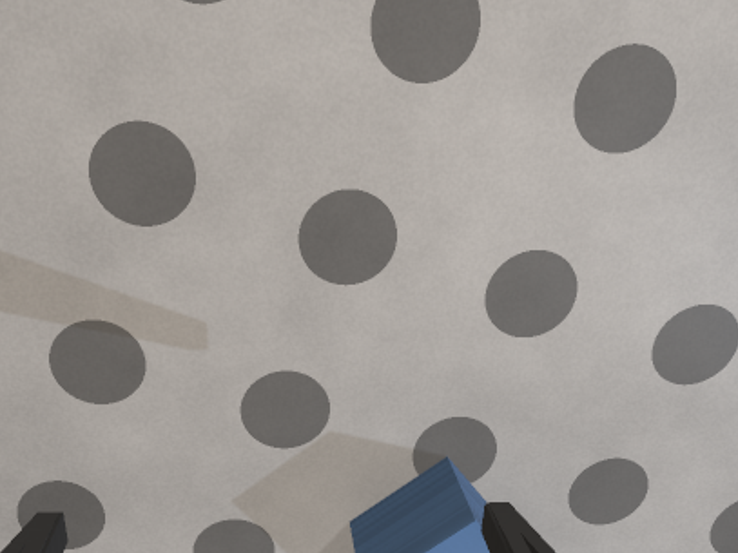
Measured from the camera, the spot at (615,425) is 6.2 inches away.
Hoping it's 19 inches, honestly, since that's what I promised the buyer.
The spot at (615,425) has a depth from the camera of 6.2 inches.
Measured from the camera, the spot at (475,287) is 5.5 inches away.
